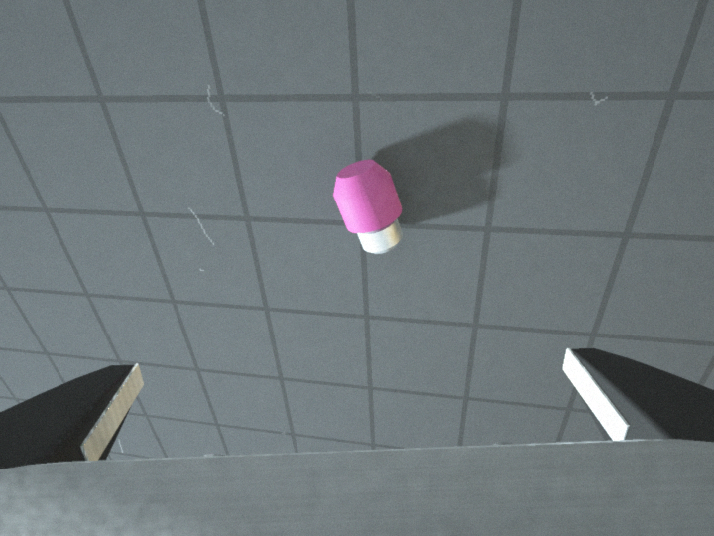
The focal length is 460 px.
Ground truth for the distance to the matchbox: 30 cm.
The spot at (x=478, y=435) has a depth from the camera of 28 cm.
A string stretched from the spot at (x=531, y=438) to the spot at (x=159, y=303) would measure 23 cm.
